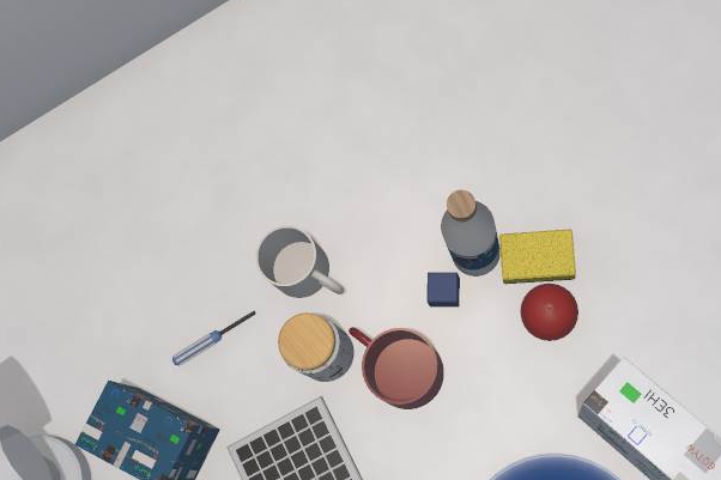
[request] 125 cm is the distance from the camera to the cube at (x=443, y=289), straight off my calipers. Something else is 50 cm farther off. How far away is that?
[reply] 175 cm
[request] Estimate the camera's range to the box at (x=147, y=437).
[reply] approx. 121 cm
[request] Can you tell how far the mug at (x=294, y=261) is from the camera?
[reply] approx. 132 cm
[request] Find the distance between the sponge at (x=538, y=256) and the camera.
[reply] approx. 125 cm
